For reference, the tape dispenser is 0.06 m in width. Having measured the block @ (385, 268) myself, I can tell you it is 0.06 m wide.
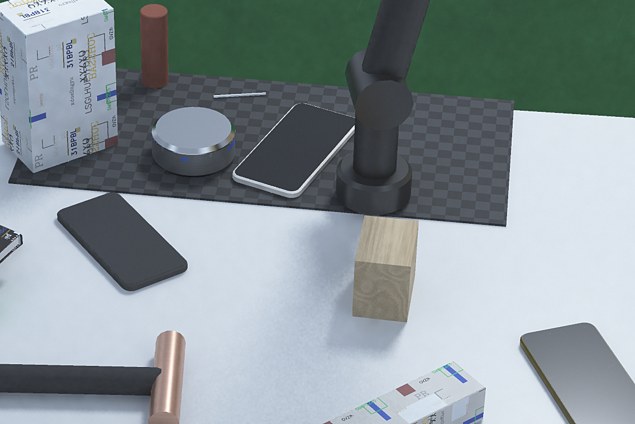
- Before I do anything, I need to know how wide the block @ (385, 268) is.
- 0.06 m
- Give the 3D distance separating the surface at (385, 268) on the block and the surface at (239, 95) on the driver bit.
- about 0.44 m
